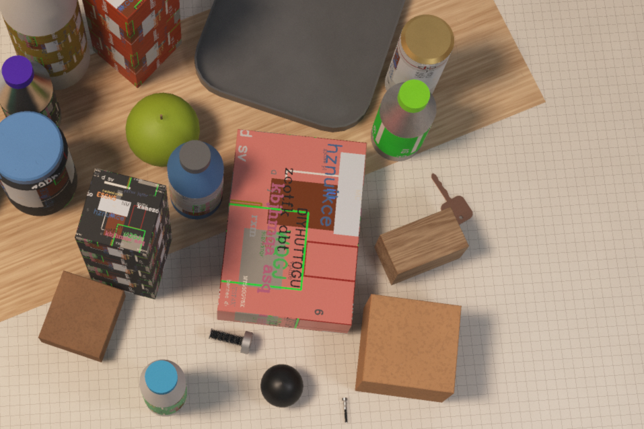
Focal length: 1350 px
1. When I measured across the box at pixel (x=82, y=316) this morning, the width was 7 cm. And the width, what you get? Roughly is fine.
7 cm
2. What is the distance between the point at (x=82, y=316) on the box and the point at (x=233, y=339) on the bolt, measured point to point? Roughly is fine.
16 cm
